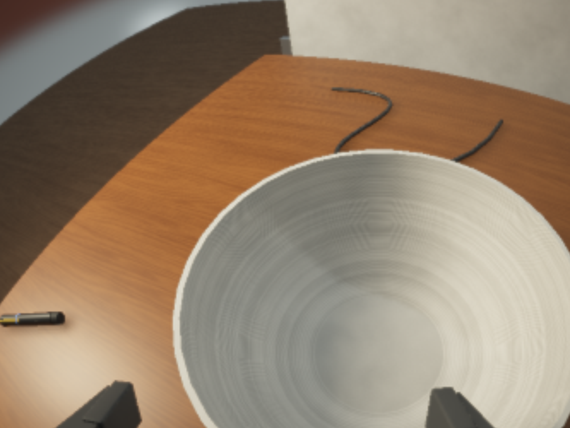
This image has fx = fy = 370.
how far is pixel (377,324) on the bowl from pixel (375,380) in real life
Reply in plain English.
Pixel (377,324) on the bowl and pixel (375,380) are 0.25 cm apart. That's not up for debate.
0.25 cm can't be right. It looks like about 3.6 cm.
